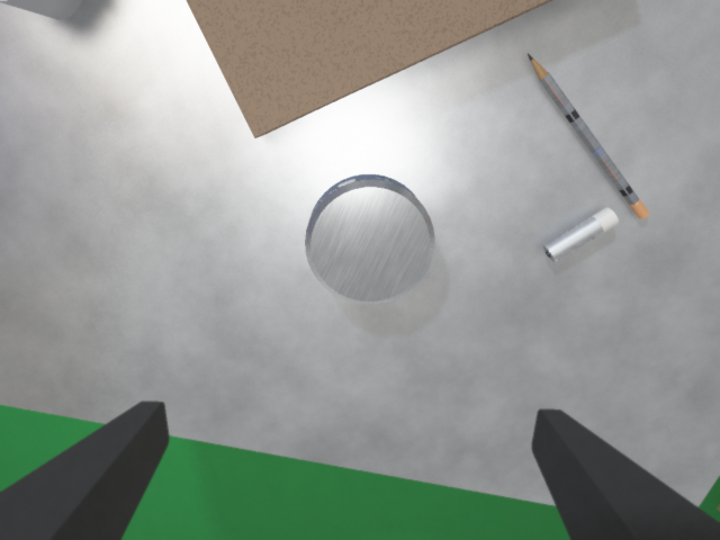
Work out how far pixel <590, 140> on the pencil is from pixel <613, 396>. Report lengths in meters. Roughly 0.217 m.
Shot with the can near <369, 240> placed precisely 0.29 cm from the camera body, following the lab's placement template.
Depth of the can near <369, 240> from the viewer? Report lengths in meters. I think there's been a mix-up: it looks like 0.288 m, not 0.29 cm.
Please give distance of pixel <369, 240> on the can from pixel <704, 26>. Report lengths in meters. Looks like 0.251 m.
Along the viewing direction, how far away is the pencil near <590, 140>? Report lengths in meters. The depth is 0.298 m.
